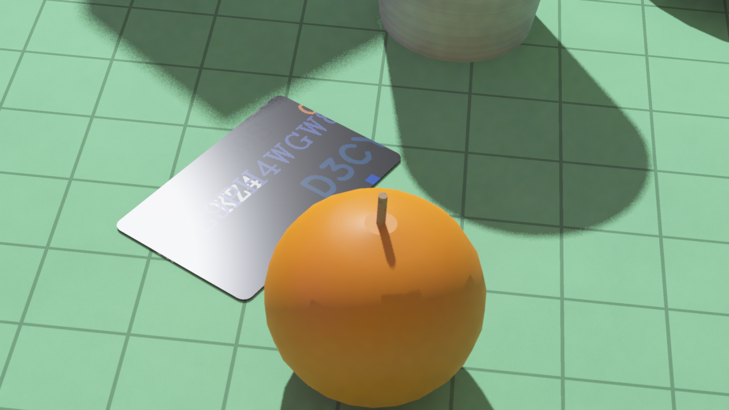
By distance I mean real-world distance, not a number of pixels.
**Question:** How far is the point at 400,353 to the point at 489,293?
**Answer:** 77 mm.

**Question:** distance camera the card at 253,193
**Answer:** 496 mm.

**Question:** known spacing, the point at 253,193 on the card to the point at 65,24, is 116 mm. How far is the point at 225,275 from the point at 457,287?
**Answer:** 93 mm.

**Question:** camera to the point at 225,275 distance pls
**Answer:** 470 mm.

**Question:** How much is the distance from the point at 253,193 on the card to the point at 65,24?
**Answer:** 116 mm.

